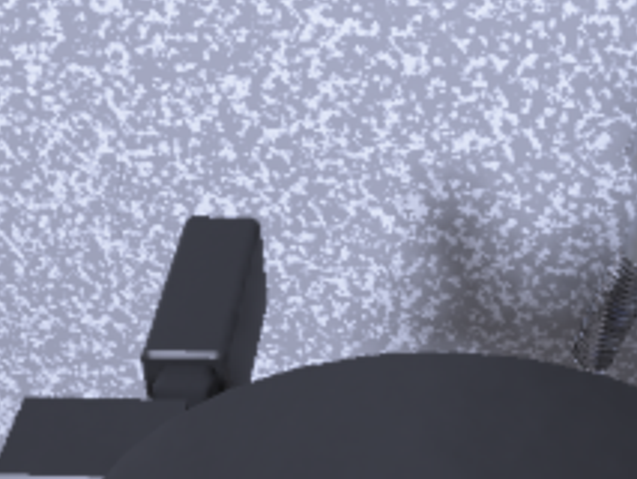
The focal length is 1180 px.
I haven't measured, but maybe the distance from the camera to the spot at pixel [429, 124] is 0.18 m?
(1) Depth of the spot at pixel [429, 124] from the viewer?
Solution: Close to 0.24 m.
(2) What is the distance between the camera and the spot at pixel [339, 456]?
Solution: 0.08 m or so.
